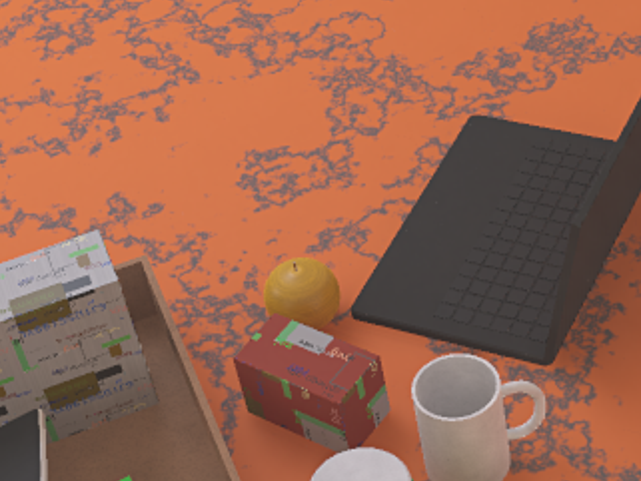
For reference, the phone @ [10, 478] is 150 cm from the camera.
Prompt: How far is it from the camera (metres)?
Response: 1.5m

